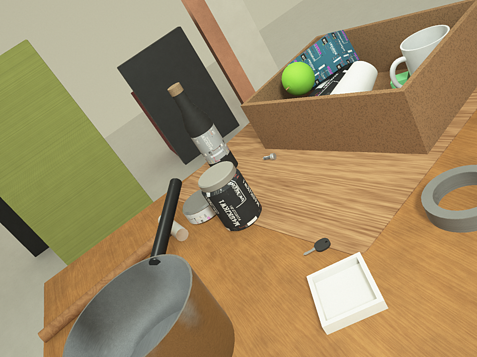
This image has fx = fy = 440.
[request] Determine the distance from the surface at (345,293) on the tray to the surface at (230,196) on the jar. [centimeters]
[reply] 27 cm
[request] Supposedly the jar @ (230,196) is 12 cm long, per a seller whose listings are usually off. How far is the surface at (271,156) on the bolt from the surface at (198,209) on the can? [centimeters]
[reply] 20 cm
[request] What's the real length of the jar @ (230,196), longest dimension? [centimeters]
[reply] 13 cm
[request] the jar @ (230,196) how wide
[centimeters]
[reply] 8 cm
